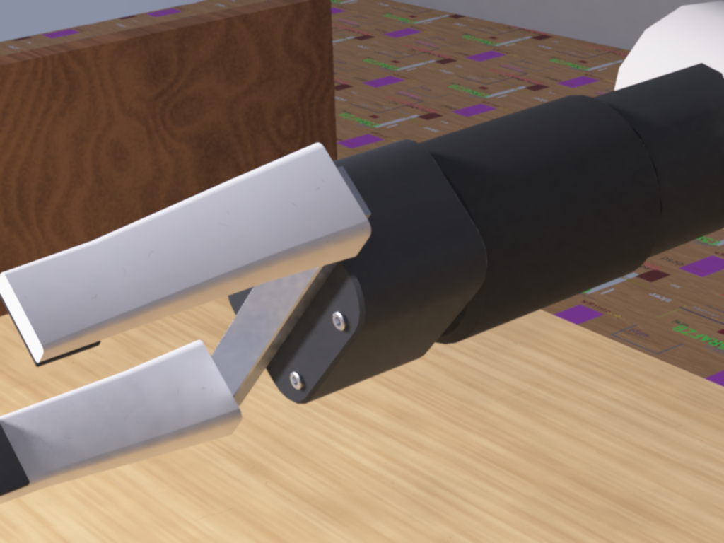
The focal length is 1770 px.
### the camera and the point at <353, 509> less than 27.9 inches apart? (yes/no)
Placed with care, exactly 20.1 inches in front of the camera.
yes

